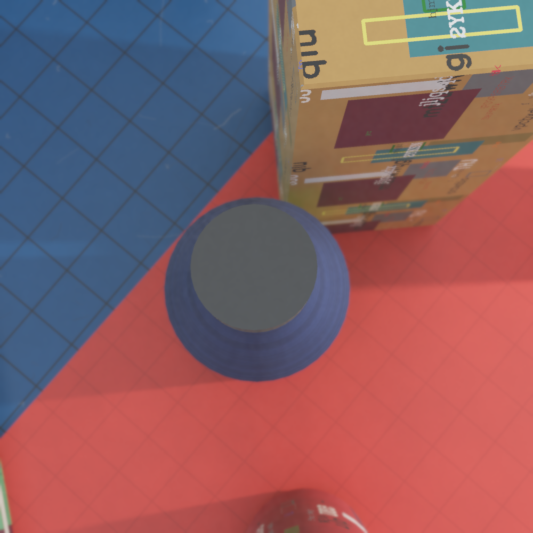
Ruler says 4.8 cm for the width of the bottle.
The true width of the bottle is 4.8 cm.
